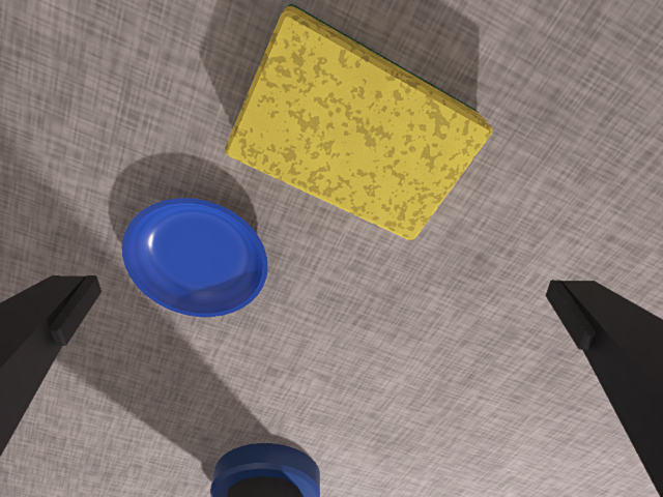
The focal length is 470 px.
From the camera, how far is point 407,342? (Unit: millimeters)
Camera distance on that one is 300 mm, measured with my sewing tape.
300
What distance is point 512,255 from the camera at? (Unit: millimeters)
264
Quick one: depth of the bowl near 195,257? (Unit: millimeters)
258
